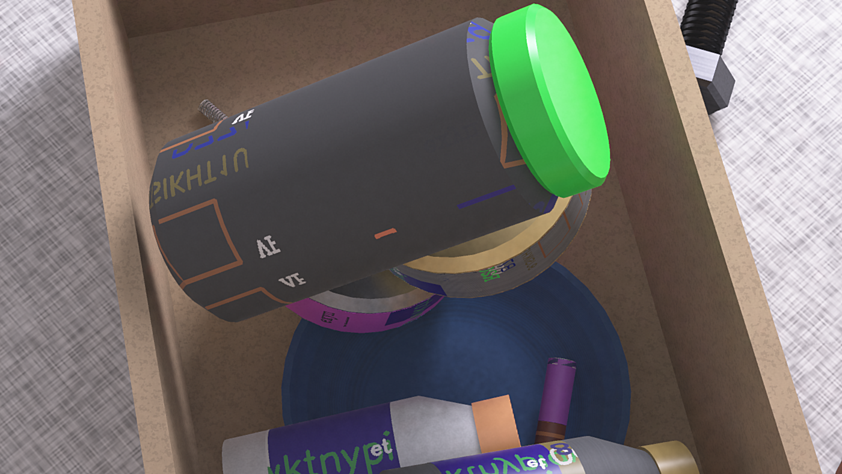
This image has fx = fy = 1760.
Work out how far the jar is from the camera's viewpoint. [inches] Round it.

20

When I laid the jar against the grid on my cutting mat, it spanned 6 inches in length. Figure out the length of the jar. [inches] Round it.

6

